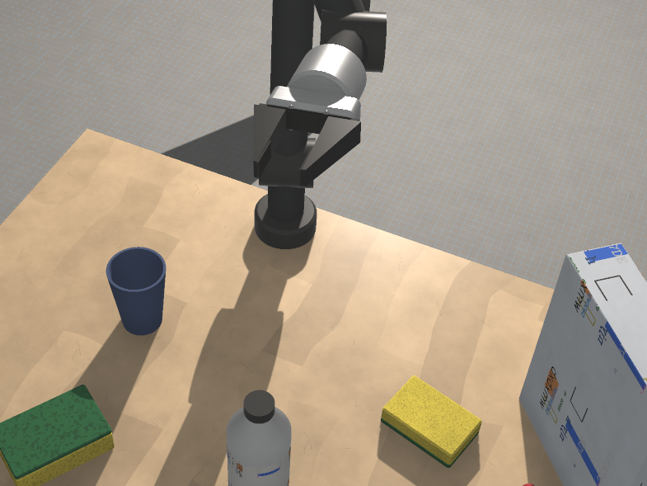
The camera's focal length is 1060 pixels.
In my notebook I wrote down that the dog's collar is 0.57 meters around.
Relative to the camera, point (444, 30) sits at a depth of 2.94 meters.
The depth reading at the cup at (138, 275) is 1.25 meters.
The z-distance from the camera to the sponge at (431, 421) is 1.17 meters.
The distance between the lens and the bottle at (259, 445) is 1.02 meters.
